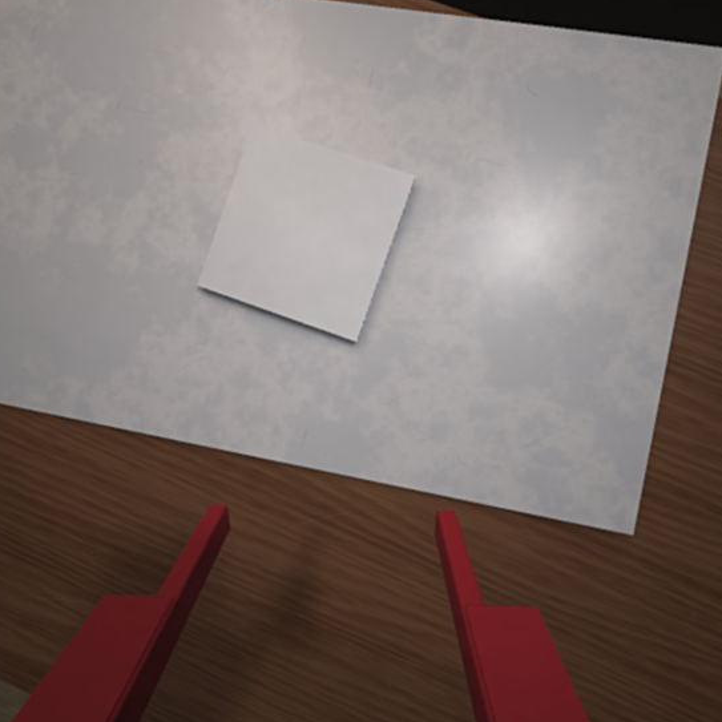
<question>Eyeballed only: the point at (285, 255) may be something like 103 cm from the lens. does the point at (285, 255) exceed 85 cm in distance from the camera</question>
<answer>no</answer>
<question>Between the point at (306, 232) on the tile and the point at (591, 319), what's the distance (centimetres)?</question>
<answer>19 cm</answer>
